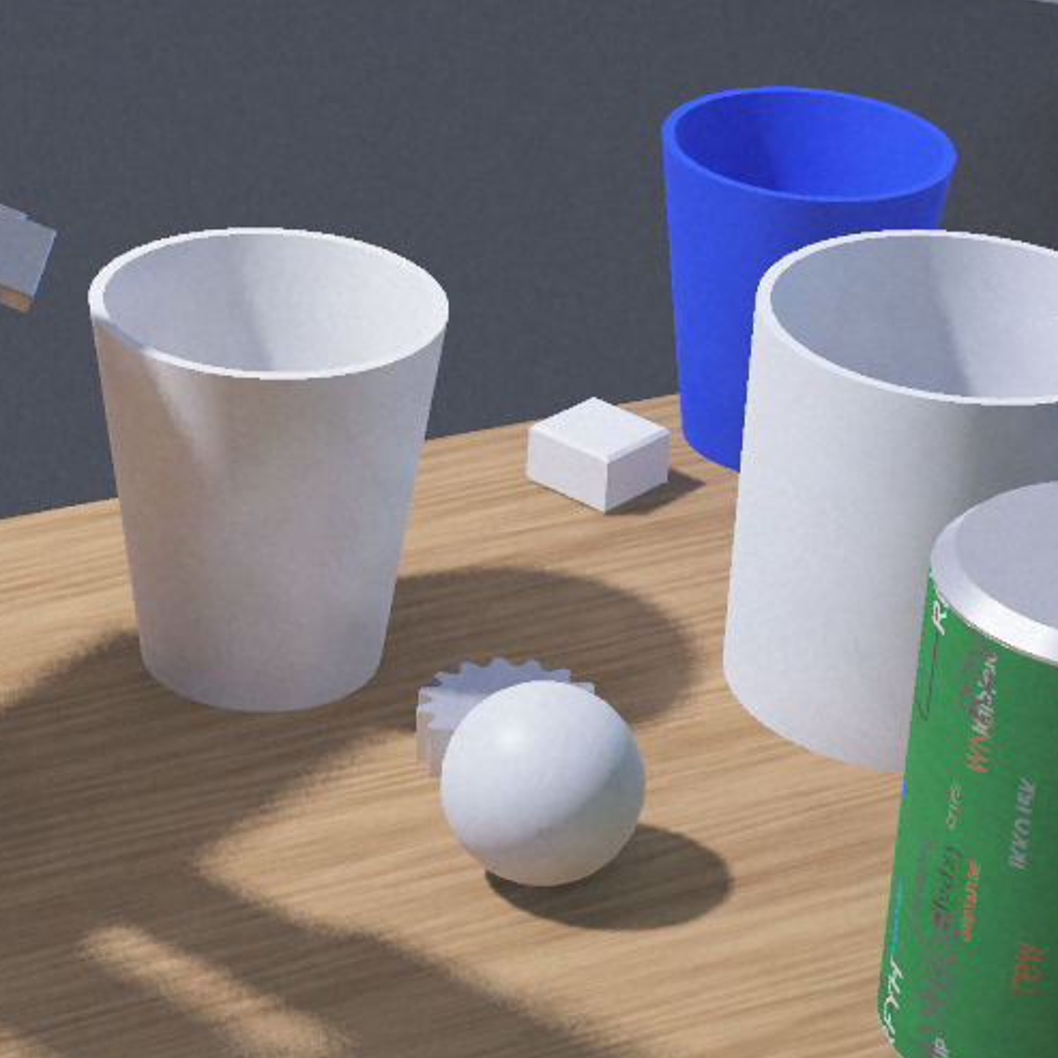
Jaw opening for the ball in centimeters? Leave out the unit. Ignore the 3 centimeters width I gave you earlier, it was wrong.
4
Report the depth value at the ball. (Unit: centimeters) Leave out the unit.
79
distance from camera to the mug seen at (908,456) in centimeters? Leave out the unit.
83
